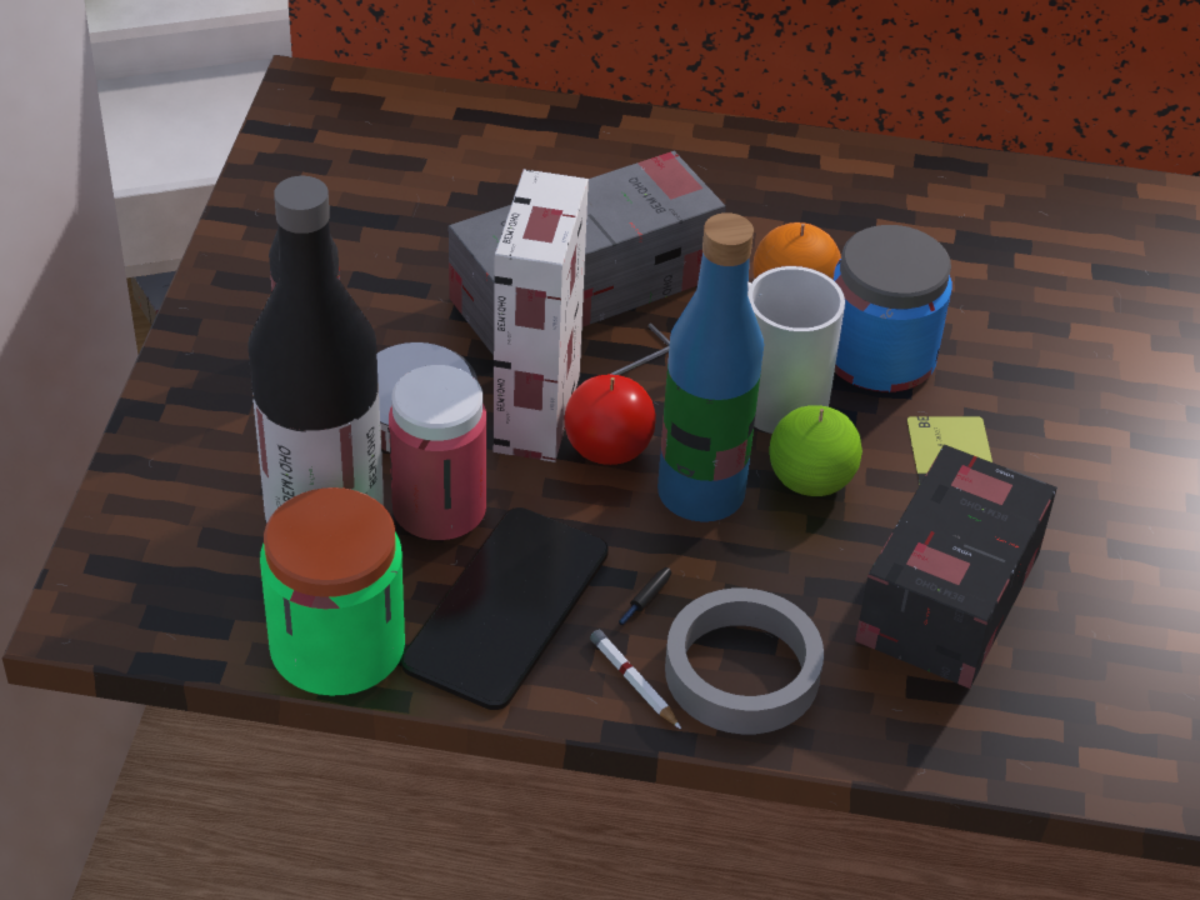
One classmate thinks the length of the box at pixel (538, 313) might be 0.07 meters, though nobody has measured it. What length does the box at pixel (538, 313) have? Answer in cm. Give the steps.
Distance ≈ 148.0 cm
Opposite edges: (531, 458), (543, 173)
Size in the image = √((543 - 531)² + (458 - 173)²) = 285 px
Focal length ≈ 2220 px
Physical size = distance · size in the image / focal length = 148.0 · 285 / 2220 = 19.0 cm
